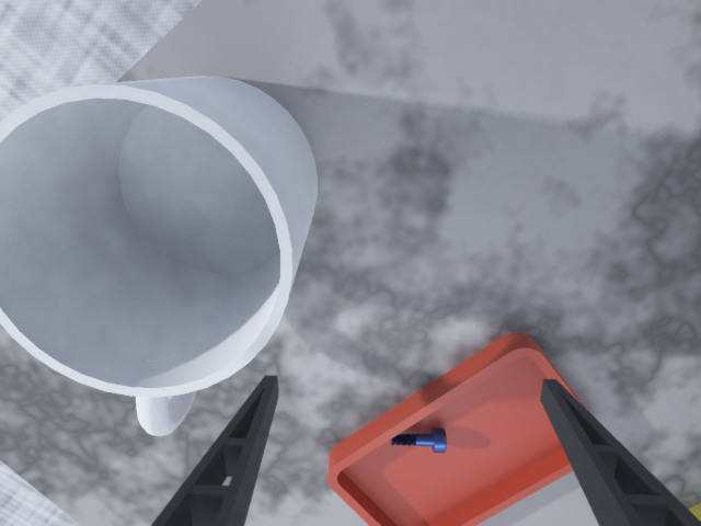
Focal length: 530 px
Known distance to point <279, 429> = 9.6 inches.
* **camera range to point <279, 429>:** 9.6 inches
